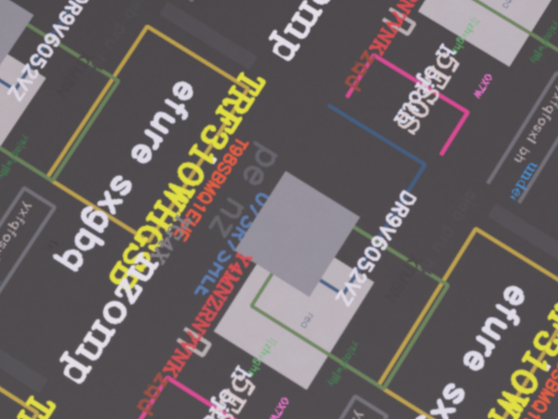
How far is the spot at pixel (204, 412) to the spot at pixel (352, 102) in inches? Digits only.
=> 2.3
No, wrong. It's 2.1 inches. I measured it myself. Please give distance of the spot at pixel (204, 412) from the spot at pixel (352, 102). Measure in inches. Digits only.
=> 2.1
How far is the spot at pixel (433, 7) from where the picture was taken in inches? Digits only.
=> 15
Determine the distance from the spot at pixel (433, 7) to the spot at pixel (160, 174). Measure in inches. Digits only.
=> 2
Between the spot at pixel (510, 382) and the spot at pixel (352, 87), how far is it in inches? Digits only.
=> 2
